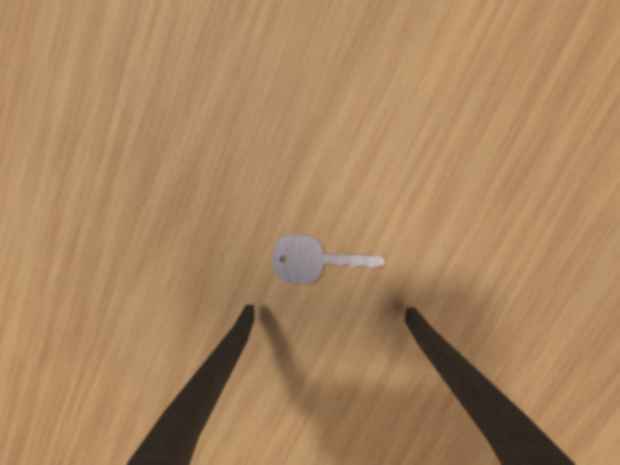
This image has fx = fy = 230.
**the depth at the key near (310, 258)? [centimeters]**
13 cm

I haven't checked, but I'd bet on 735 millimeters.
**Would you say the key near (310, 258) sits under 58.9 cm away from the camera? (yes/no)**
Yes

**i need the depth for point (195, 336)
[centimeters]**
14.2 cm

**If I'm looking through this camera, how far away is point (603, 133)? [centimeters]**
11.9 cm

